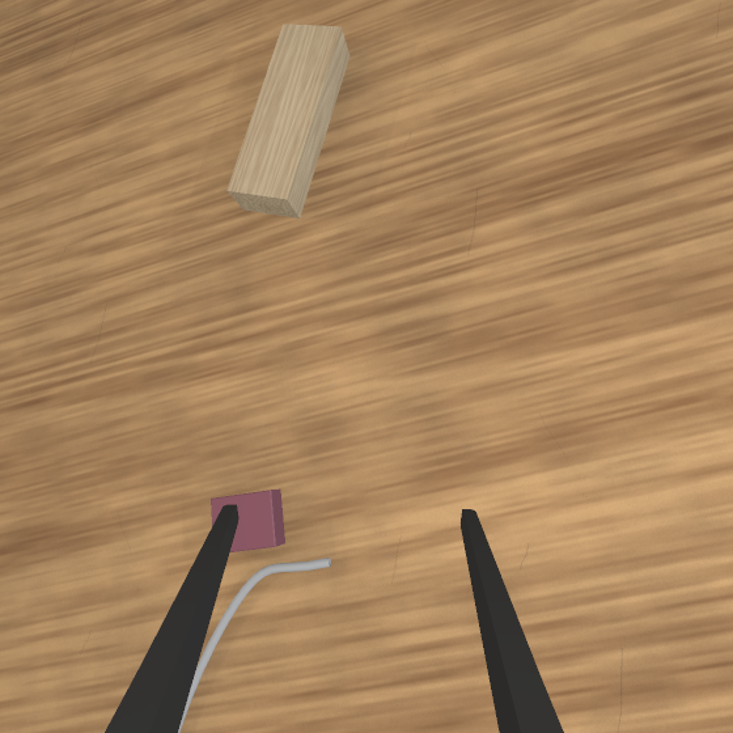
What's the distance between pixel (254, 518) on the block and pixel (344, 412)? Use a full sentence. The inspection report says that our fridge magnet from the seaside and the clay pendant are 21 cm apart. Pixel (254, 518) on the block and pixel (344, 412) are 7.9 cm apart.
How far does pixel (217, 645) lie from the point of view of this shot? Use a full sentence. The distance from the camera to pixel (217, 645) is 28.1 cm.
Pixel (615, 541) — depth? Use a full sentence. Pixel (615, 541) is at a depth of 25.1 cm.
